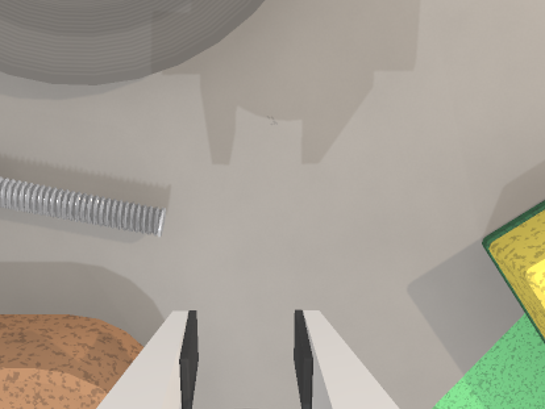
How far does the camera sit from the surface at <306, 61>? 8.6 inches
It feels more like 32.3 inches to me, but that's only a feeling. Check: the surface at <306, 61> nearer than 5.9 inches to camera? no
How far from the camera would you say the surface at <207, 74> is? 8.5 inches
